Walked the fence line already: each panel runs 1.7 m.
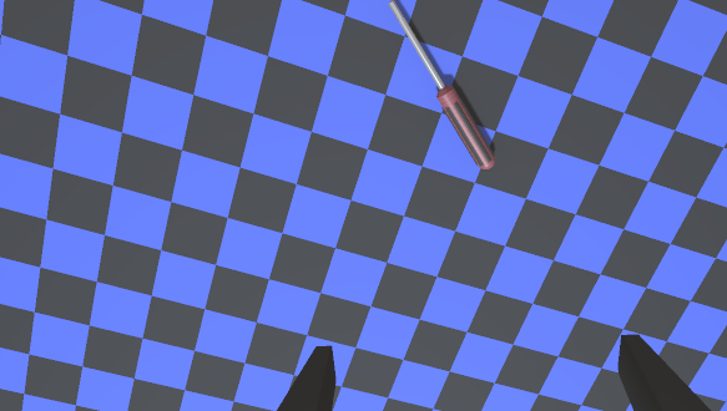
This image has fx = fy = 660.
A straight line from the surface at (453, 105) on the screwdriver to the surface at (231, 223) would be 0.154 m long.
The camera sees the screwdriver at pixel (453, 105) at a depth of 0.372 m.
